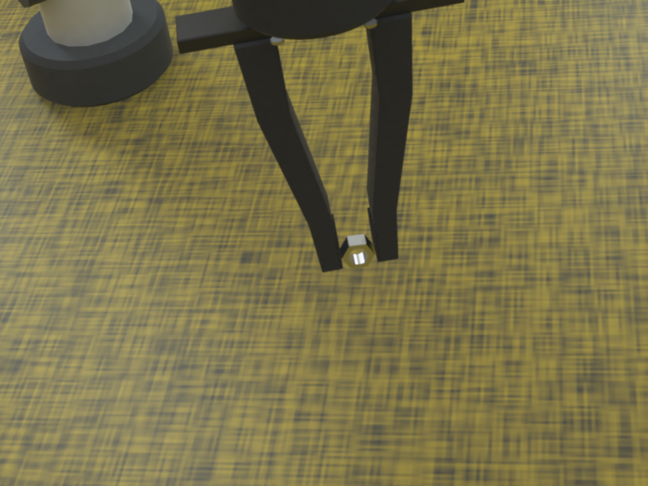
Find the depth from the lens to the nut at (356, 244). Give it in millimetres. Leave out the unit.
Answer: 561
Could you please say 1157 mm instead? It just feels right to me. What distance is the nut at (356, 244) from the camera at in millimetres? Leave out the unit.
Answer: 561
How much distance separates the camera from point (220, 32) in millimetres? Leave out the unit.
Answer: 487
